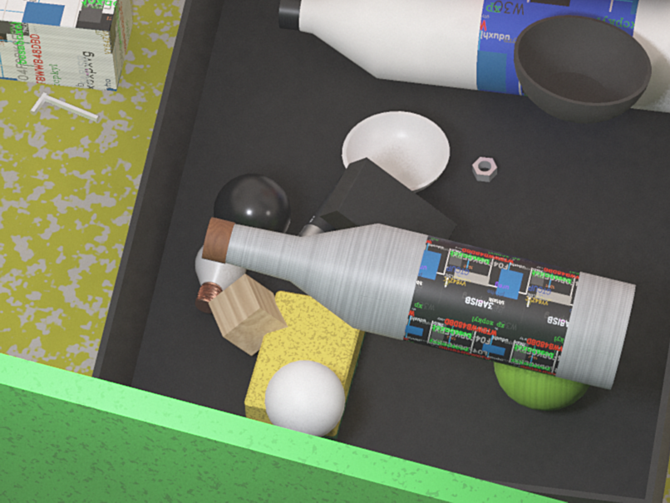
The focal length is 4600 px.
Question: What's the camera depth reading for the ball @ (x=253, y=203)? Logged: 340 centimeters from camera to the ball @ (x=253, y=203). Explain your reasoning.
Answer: Depth ~ 340.0 cm (your figure)
There's nothing to calculate: the depth is 340.0 cm.
